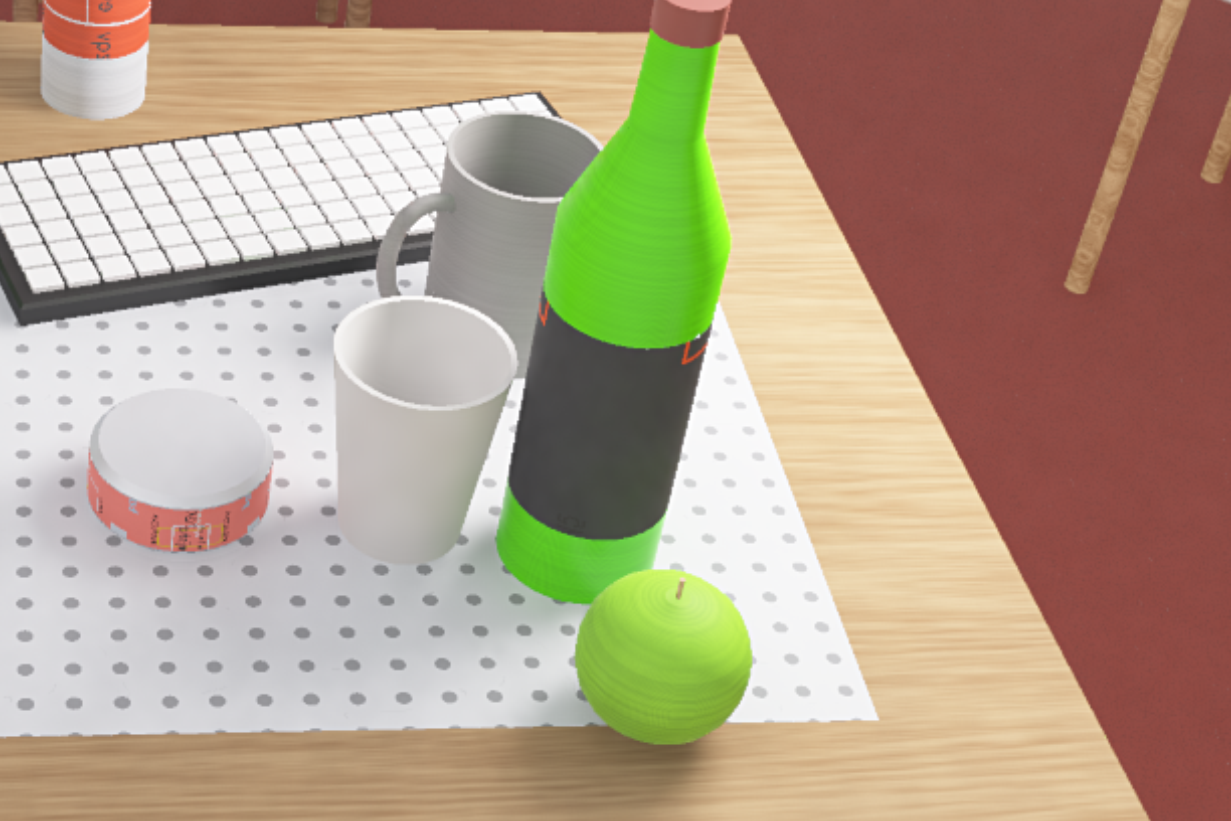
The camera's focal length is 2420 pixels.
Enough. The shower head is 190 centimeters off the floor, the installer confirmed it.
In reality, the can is 8.2 centimeters wide.
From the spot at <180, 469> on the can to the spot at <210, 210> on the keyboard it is 23.6 centimeters.
